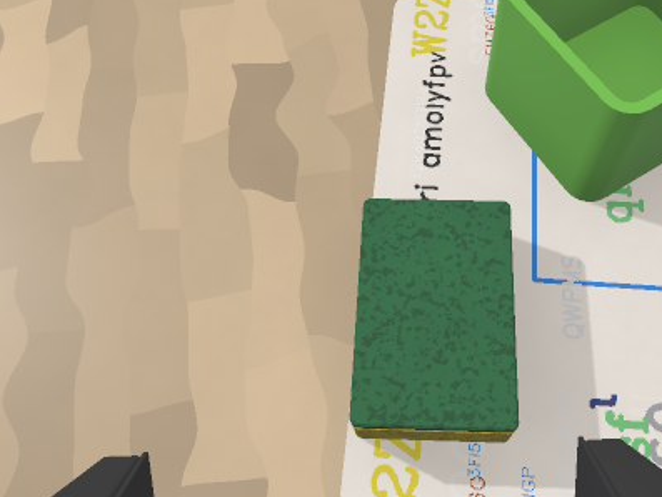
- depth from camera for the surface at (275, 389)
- 334 millimeters
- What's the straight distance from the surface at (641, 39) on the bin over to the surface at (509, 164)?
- 124 millimeters
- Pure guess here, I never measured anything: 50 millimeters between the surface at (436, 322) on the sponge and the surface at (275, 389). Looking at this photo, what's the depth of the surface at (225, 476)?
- 319 millimeters
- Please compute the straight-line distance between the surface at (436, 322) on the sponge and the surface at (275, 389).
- 89 millimeters
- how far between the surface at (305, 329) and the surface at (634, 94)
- 236 millimeters
